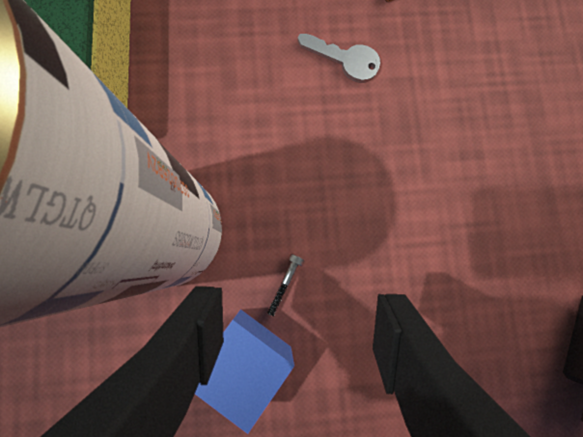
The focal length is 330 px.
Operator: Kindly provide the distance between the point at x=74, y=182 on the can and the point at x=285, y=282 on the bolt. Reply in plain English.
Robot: The direct distance between the point at x=74, y=182 on the can and the point at x=285, y=282 on the bolt works out to 119 mm.
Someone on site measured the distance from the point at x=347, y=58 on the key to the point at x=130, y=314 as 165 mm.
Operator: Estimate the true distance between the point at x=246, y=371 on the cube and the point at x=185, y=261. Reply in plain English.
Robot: As the crow flies, the point at x=246, y=371 on the cube to the point at x=185, y=261 is 49 mm.
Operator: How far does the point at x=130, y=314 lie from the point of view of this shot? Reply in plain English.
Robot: The point at x=130, y=314 has a depth from the camera of 154 mm.
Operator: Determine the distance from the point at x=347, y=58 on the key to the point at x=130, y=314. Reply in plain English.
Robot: From the point at x=347, y=58 on the key to the point at x=130, y=314 it is 165 mm.
